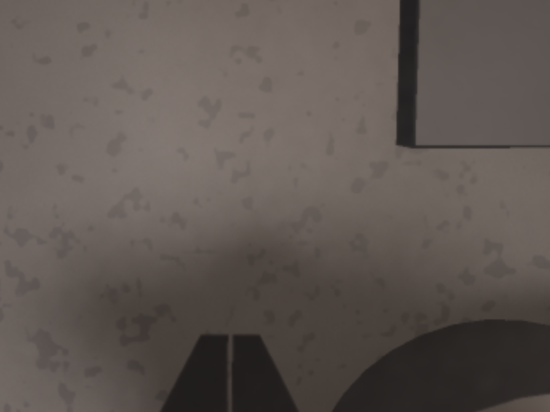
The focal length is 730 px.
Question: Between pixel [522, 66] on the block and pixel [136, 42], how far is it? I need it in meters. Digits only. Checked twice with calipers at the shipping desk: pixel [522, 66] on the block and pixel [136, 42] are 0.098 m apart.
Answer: 0.098

